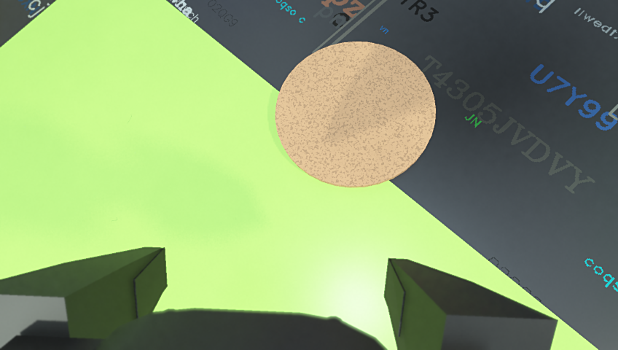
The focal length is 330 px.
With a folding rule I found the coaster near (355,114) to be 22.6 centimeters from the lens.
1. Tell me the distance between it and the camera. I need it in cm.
22.6 centimeters.
